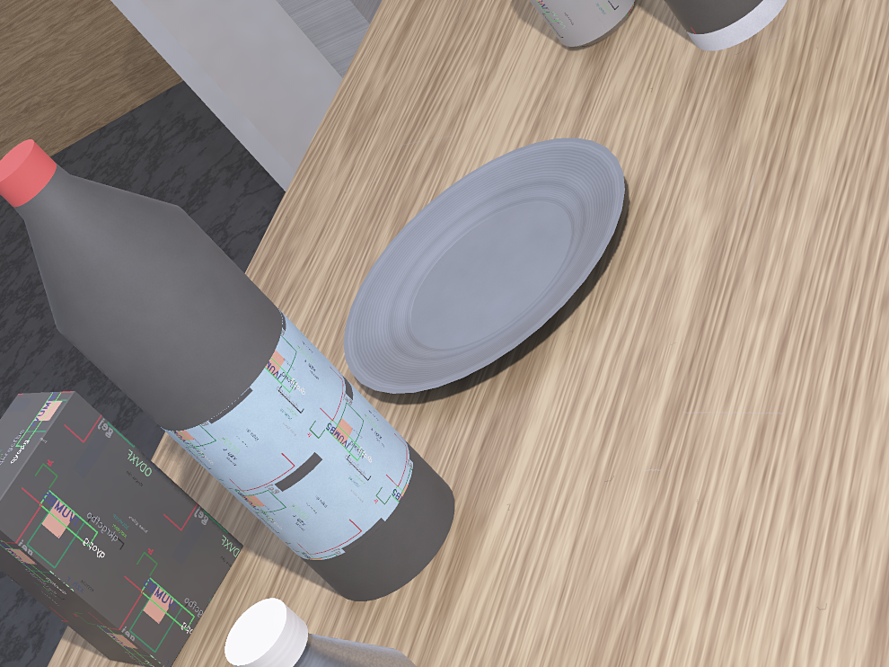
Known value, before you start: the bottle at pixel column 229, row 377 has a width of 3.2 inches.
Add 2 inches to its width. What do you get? 5.2 inches
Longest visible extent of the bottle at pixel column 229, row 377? 11.9 inches
